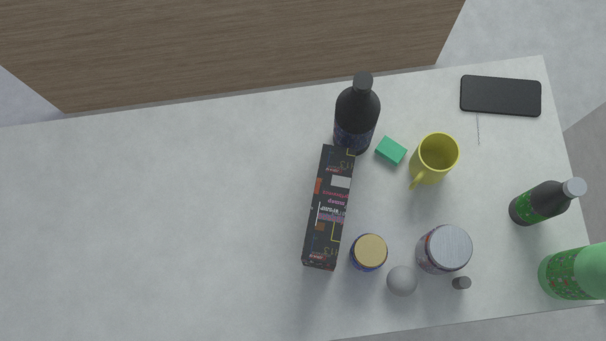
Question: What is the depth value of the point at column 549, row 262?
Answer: 40.3 inches.

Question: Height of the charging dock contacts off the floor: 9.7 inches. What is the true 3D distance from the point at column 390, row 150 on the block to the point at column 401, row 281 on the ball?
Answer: 9.9 inches.

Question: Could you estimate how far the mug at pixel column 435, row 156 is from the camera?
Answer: 44 inches.

